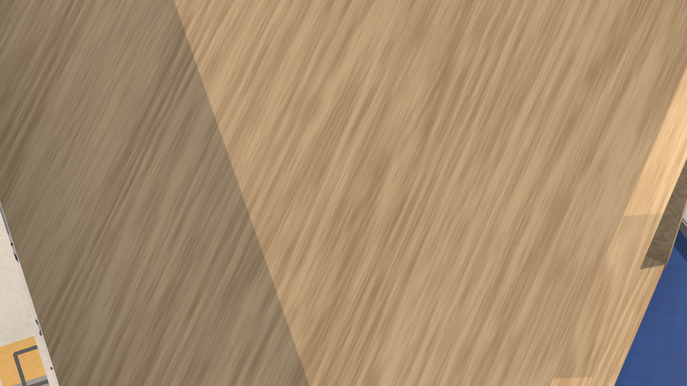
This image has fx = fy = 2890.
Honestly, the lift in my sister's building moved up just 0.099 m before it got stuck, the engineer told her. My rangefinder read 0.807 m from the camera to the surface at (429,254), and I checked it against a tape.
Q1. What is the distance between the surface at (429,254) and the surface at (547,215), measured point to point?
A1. ~0.035 m

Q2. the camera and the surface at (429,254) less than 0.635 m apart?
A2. no

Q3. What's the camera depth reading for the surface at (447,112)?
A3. ~0.822 m

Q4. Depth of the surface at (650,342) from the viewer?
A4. ~1.317 m

